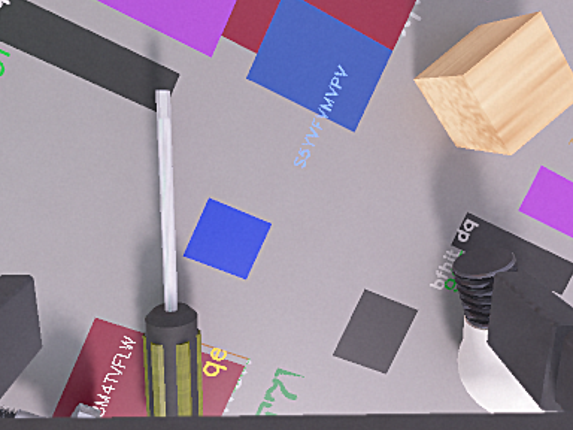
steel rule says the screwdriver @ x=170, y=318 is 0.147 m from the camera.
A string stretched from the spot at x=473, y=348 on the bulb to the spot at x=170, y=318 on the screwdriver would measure 0.099 m.
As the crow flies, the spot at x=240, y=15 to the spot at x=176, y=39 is 0.02 m.
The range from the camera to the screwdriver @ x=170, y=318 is 0.147 m.
